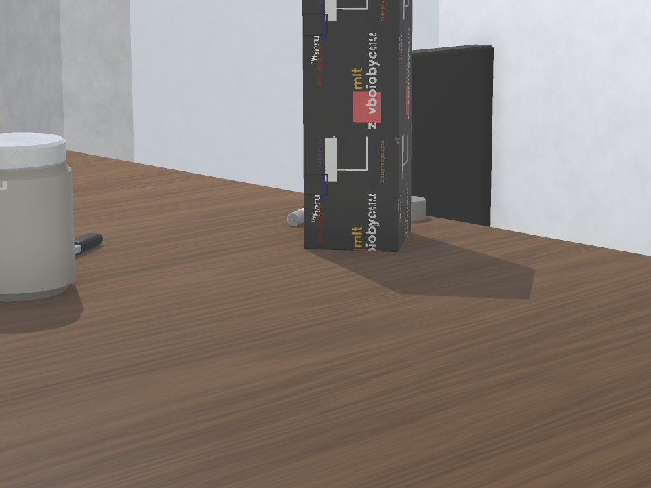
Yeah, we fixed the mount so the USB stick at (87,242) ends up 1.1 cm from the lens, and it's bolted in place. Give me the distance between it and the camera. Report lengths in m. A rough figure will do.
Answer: About 1.11 metres, going by the photo. Is 1.1 cm a typo?
